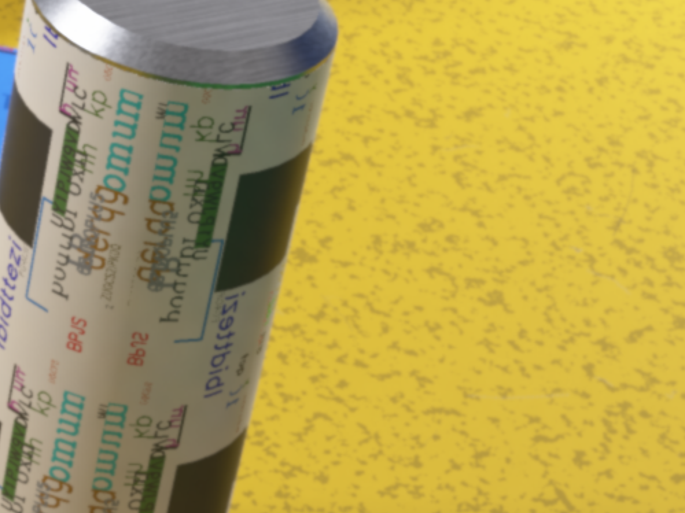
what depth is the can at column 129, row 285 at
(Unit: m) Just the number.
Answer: 0.494
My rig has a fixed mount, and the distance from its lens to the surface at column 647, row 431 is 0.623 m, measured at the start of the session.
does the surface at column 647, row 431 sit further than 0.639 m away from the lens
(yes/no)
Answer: no
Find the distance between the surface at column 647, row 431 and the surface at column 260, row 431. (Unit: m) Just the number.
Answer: 0.086
